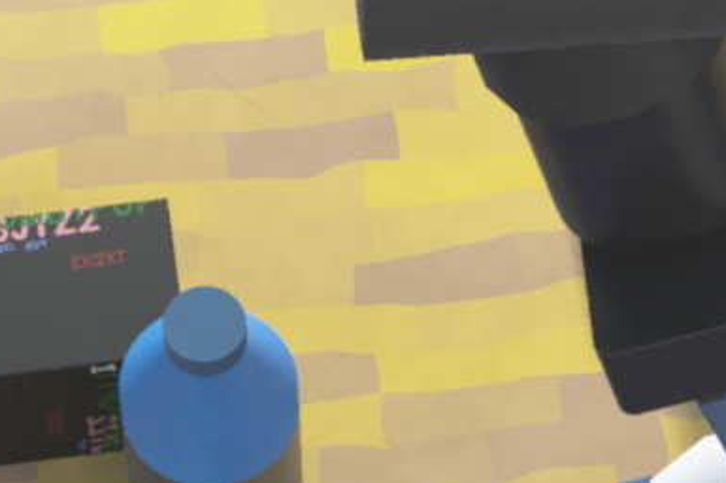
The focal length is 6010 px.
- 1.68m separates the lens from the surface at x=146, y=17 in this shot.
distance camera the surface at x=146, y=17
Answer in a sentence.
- The depth is 1.68m.
